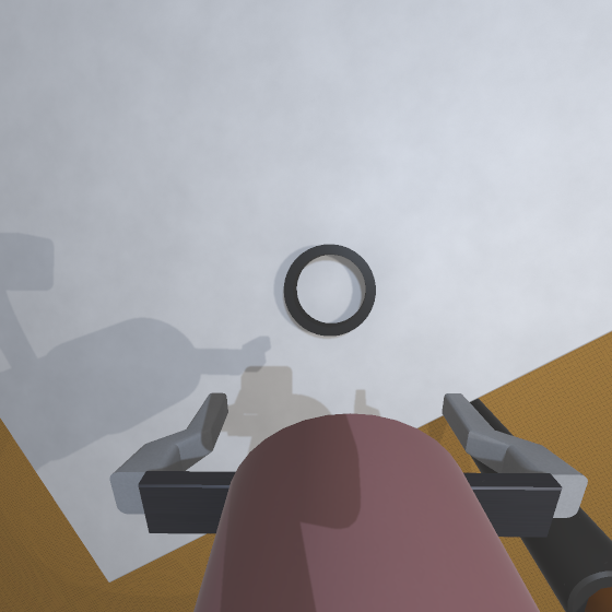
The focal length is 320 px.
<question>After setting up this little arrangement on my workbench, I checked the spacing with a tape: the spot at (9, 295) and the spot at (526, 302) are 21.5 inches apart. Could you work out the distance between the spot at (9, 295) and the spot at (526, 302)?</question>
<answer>I'll go with the given 21.5 inches.</answer>
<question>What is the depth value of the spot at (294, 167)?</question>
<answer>The camera is 11.9 inches from the spot at (294, 167).</answer>
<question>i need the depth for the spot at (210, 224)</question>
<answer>12.7 inches from the camera.</answer>
